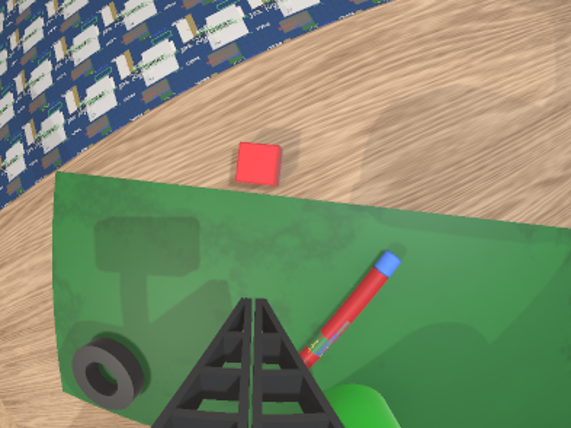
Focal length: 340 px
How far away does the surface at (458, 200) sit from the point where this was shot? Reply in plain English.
The depth is 21 centimeters.

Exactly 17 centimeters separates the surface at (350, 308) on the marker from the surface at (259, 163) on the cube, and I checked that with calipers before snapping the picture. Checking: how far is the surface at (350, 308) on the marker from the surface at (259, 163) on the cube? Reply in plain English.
Using the given value, 17 centimeters.

